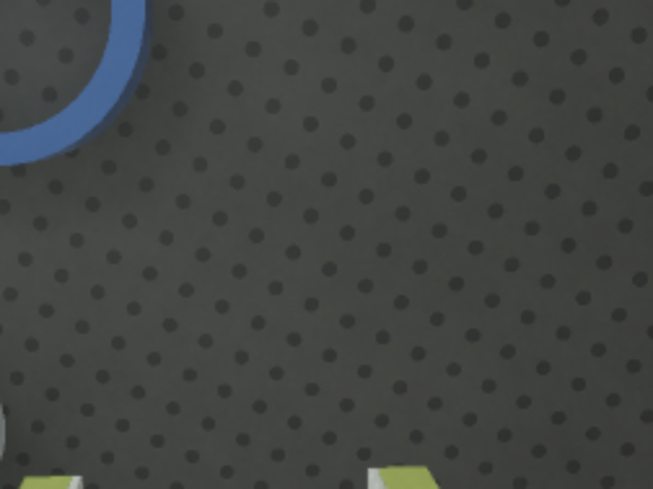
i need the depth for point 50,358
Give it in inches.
9.4

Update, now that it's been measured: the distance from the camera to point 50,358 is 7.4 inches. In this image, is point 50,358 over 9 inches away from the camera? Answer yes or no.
No

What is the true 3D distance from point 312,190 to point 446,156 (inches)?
1.4

